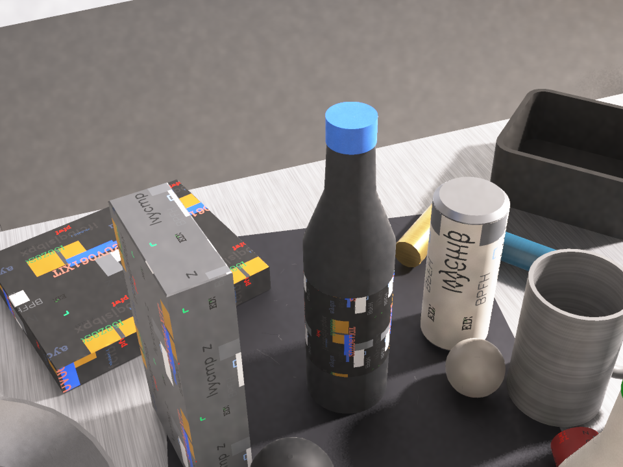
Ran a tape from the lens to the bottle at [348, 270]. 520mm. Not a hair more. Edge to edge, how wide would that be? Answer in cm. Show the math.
Distance from the camera ≈ 52.0 cm (from the question)
Opposite edges: (303, 257), (394, 257)
Span in the image = 394 - 303 = 91 px
Focal length ≈ 810 px
Actual span = distance from the camera · span in the image / focal length = 52.0 · 91 / 810 = 5.8 cm
